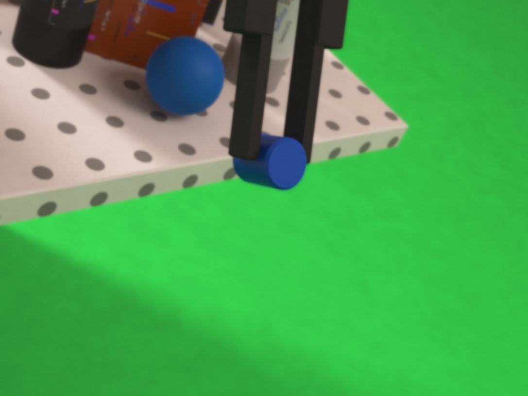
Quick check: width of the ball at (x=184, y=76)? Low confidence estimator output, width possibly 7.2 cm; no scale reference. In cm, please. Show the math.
Distance from the camera ≈ 75.8 cm
Edges: (145, 76), (224, 76)
Span in pixels = 224 − 145 = 79 px
Focal length ≈ 910 px
True span = distance from the camera × span in pixels / focal length = 75.8 × 79 / 910 = 6.6 cm
